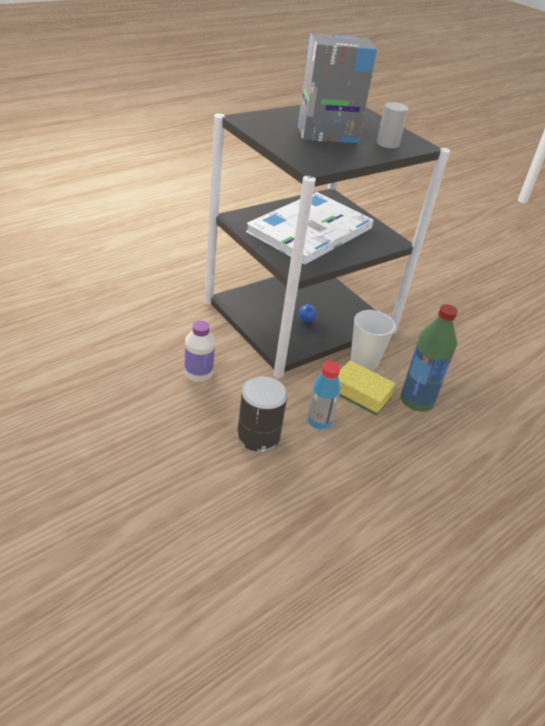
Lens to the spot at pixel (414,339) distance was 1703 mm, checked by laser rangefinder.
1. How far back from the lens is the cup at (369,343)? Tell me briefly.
It's 1518 mm away.
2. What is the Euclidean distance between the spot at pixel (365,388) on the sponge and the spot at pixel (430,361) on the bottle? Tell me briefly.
Straight line: 156 mm.
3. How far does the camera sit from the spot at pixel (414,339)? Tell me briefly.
Depth: 1703 mm.
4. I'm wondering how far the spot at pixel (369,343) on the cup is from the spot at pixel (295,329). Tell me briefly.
It comes to 213 mm.
